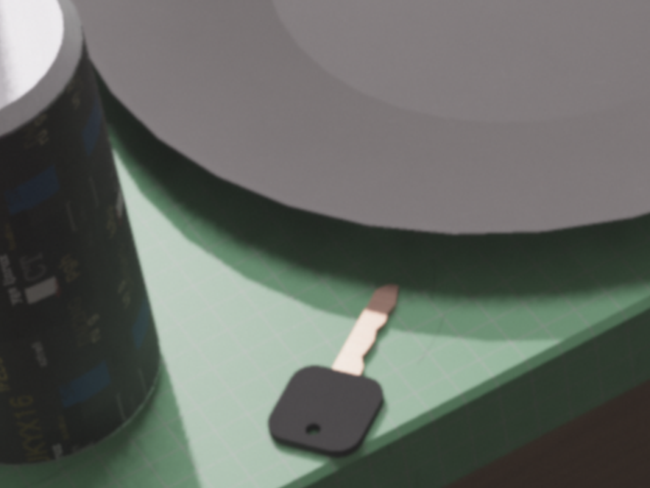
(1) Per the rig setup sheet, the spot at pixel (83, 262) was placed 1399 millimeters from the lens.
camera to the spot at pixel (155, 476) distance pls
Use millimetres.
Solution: 1449
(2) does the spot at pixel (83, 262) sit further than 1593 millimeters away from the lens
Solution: No
